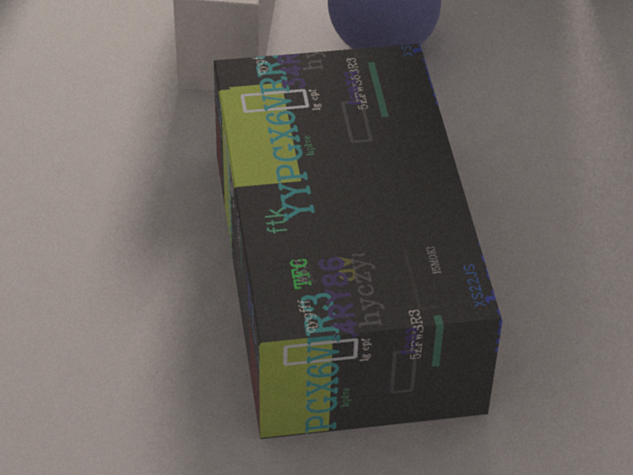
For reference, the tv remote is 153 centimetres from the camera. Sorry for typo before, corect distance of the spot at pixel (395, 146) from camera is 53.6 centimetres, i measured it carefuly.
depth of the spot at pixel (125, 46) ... 64 centimetres
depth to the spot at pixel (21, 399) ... 52 centimetres
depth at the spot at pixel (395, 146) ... 53.6 centimetres
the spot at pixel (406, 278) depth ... 49.6 centimetres
